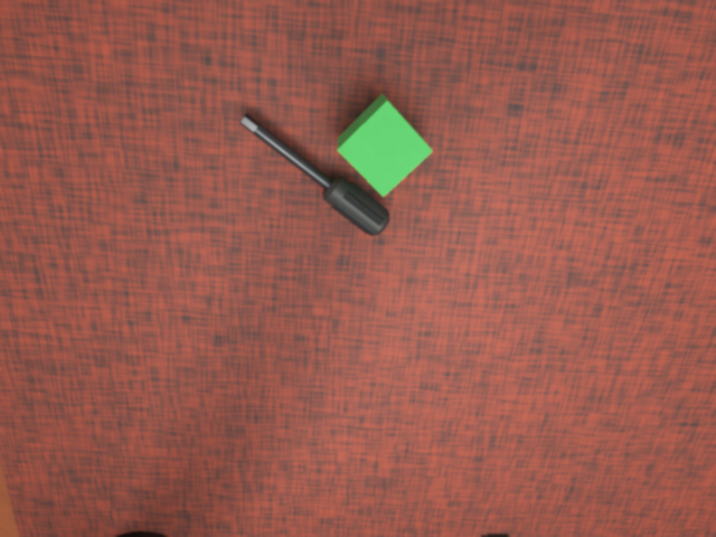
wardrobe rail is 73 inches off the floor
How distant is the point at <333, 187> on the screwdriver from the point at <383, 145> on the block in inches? 1.8
